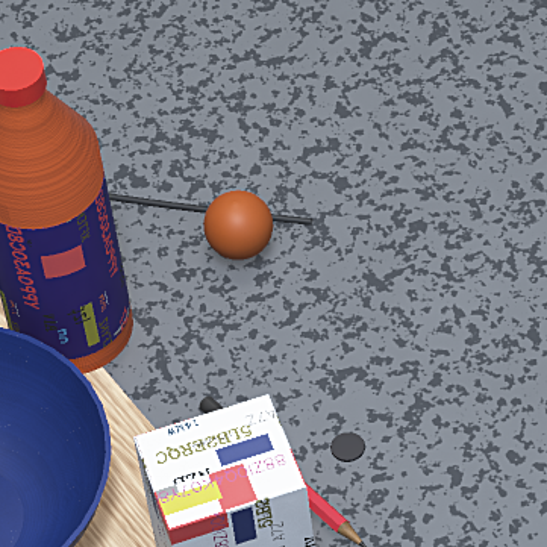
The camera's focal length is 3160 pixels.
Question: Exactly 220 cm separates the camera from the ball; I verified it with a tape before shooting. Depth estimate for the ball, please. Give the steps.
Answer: Distance = 220.0 cm (given)
Answer: 220.0 cm
